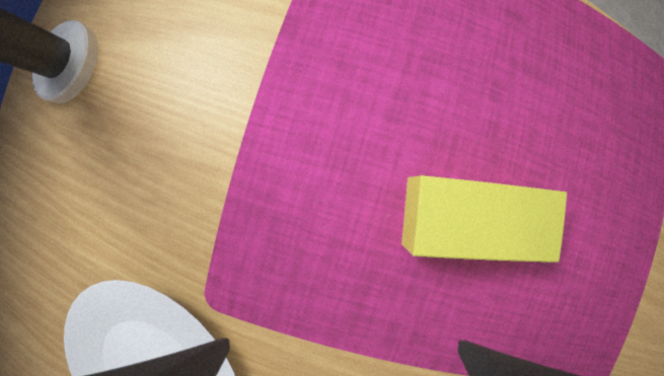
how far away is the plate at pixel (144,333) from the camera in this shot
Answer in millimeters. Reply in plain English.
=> 290 millimeters, roughly.
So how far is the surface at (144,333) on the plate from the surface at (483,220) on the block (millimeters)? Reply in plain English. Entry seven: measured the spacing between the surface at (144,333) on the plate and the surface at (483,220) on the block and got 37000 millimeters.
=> It looks closer to 320 millimeters, so I'd double-check that 37000 millimeters.
